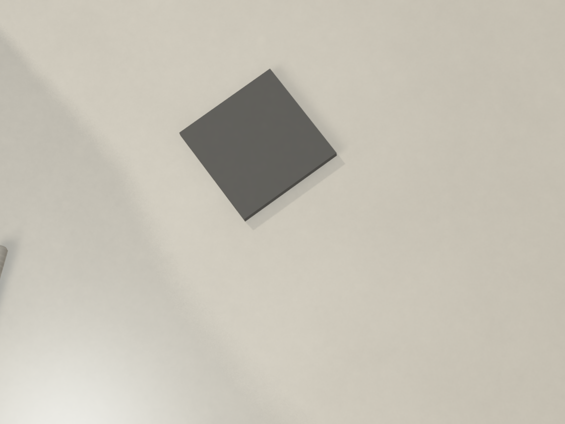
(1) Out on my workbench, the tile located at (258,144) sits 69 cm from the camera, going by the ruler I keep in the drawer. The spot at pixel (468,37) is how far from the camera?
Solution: 70.3 cm
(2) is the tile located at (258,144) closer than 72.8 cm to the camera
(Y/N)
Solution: Y
